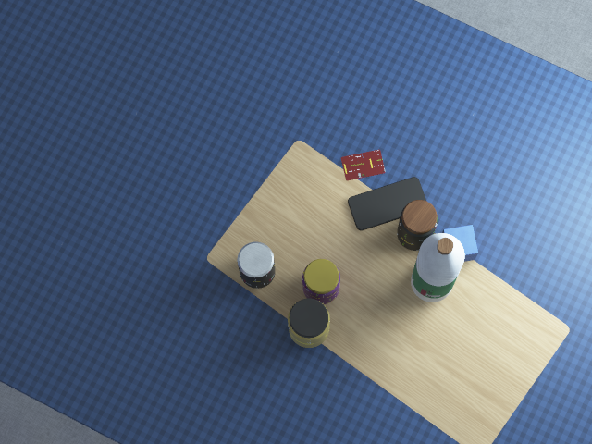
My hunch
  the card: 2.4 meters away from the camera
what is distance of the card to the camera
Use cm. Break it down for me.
Real size ~ 8.5 cm
Opposite edges: (343, 169), (382, 161)
Size in the image = sqrt((382 - 343)**2 + (169 - 161)**2) = 40 px
Focal length ~ 1400 px
Depth = focal length * real size / size in the image = 1400 * 8.5 / 40 = 297.5 cm
